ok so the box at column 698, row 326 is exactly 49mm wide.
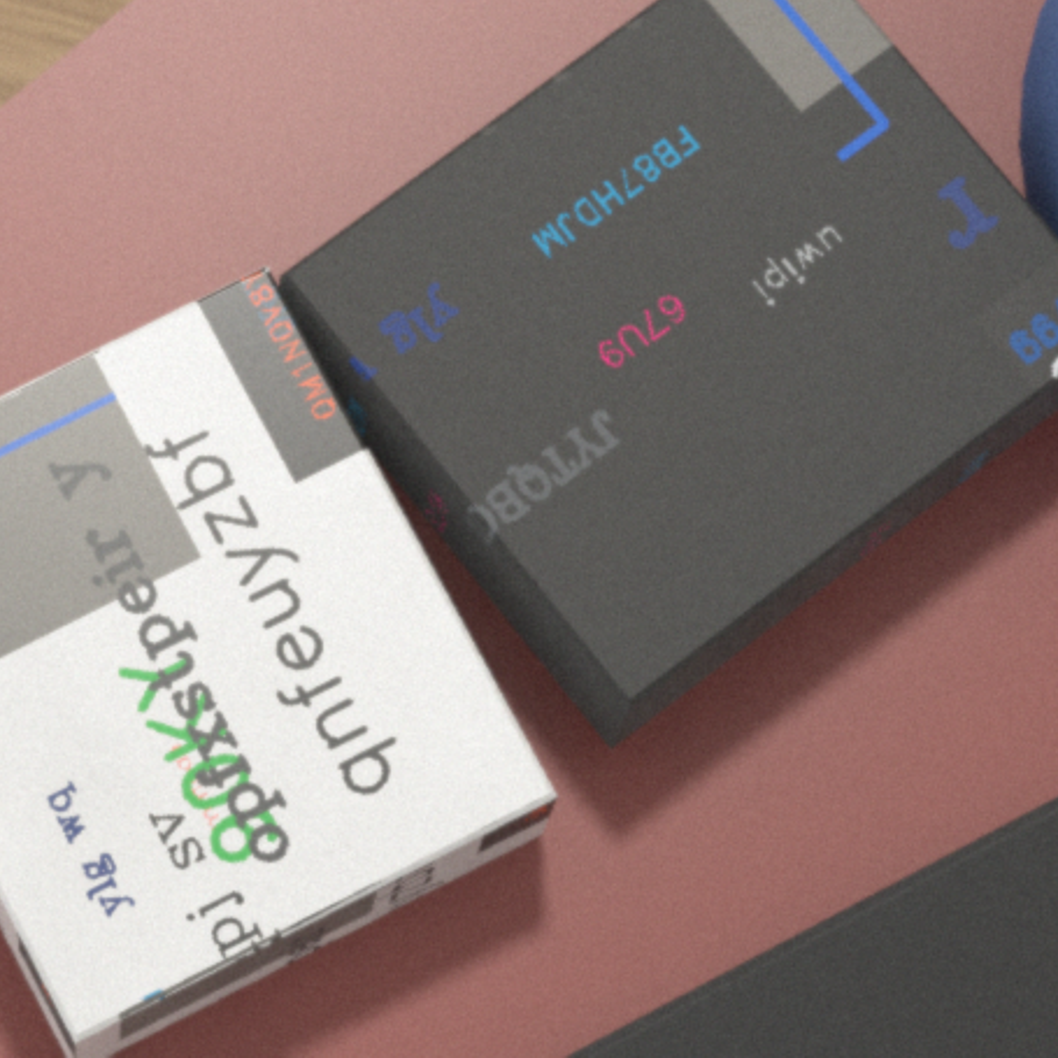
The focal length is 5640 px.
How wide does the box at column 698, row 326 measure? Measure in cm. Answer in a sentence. The box at column 698, row 326 has a width of 4.9 cm.
